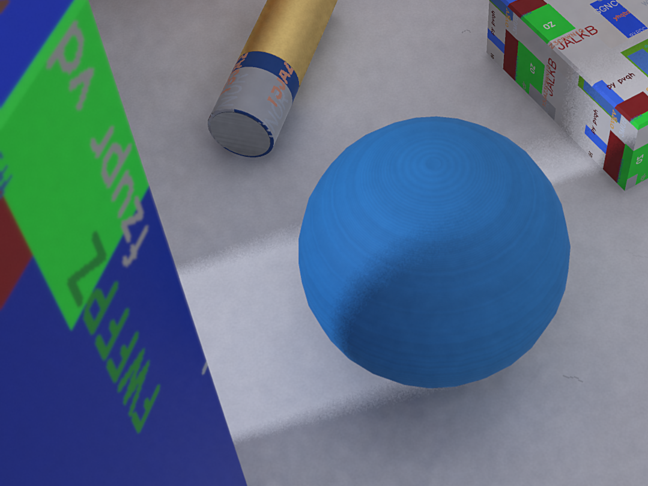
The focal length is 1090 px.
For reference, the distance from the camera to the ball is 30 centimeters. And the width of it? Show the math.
Distance = 30.0 cm, as given
Edge pixels: (303, 285), (564, 219)
Span in pixels = √((564 - 303)² + (285 - 219)²) = 269 px
Real span = distance × span in pixels / focal length = 30.0 × 269 / 1090 = 7.4 cm
